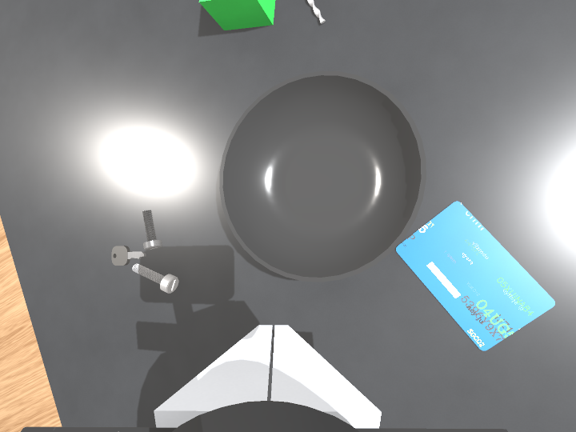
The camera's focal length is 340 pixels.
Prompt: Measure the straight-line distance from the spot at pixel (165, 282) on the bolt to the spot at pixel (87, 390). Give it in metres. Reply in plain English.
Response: Estimated: 0.15 m.

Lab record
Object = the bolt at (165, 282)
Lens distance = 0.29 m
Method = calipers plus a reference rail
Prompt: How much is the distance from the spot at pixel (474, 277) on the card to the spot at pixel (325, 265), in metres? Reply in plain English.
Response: I get 0.1 m.

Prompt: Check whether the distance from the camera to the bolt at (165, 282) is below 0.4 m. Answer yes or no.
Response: Yes.

